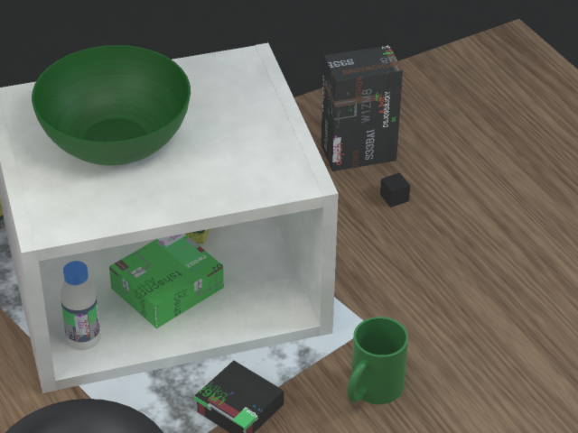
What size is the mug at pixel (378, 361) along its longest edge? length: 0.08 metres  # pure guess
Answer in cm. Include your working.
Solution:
Depth ≈ 195.8 cm
Opposite edges: (374, 403), (382, 316)
Size in the image = √((382 − 374)² + (403 − 316)²) = 87 px
Focal length ≈ 1570 px
Actual size = depth × size in the image ÷ focal length = 195.8 × 87 ÷ 1570 = 10.9 cm
